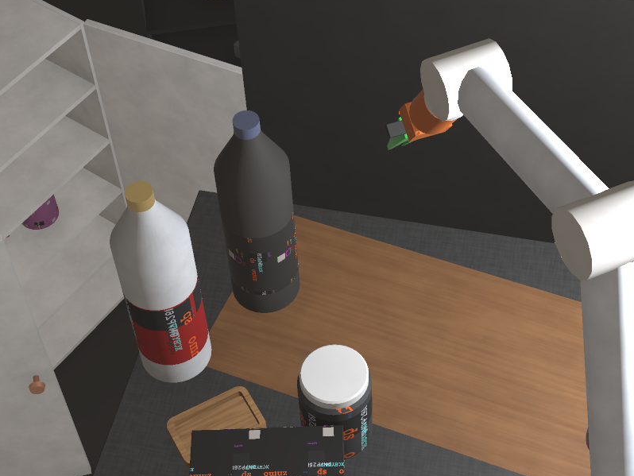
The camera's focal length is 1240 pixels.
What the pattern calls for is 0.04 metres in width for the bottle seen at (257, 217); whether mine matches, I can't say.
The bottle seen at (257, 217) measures 0.09 metres across.
